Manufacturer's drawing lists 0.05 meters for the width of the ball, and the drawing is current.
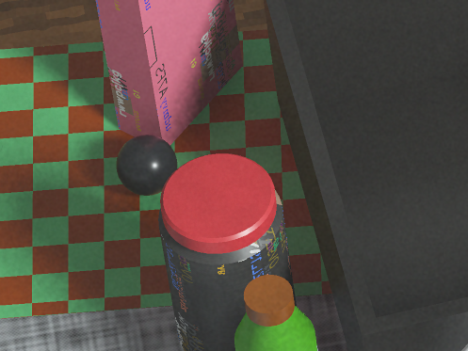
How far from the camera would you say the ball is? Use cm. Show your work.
True size: about 5.0 cm (from the question)
Opposite edges: (121, 148), (166, 178)
Size in the image = sqrt((166 - 121)^2 + (178 - 148)^2) = 54 px
Focal length: about 5390 px
Depth = focal length * true size / size in the image = 5390 * 5.0 / 54 = 499.1 cm
